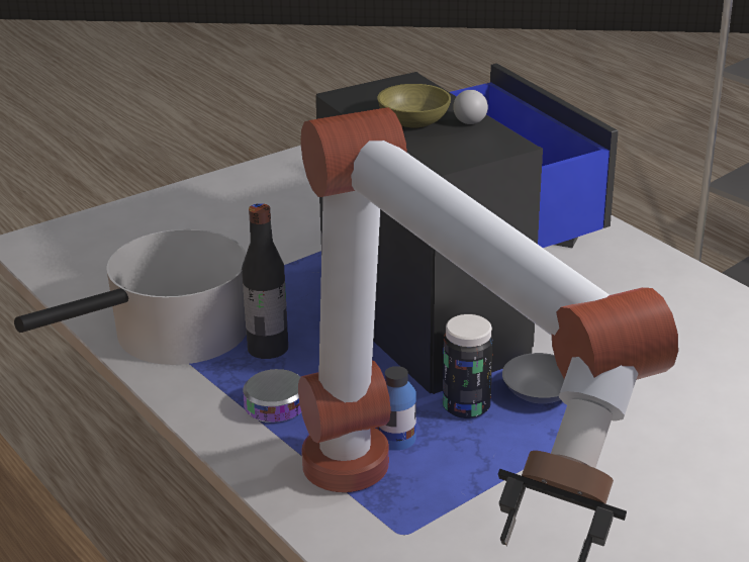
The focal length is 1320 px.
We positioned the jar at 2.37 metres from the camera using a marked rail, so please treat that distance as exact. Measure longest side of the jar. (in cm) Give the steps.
Depth = 237.0 cm (given)
Opposite edges: (465, 418), (469, 315)
Span in pixels = √((469 − 465)² + (418 − 315)²) = 103 px
Actual span = depth × span in pixels / focal length = 237.0 × 103 / 1320 = 18.5 cm
